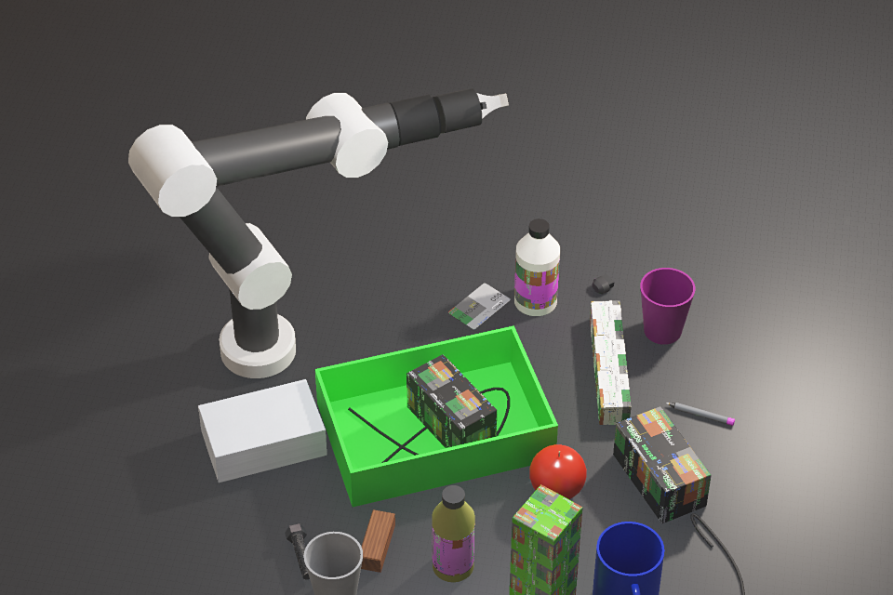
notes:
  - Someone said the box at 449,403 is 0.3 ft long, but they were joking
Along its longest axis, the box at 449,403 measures 0.5 ft.
